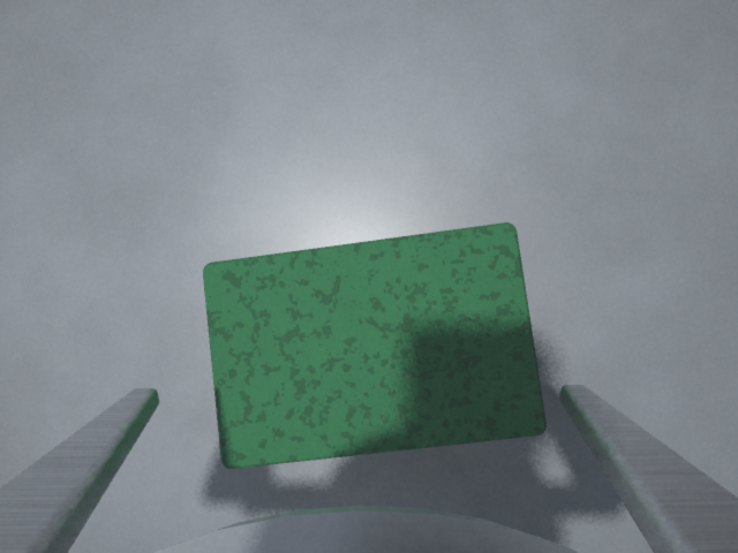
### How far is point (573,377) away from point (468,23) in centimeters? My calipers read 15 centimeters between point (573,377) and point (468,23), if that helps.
15 centimeters

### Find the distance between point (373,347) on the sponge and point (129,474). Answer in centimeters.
12.1 centimeters

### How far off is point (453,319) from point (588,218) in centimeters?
7.8 centimeters

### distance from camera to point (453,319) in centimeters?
14.1 centimeters

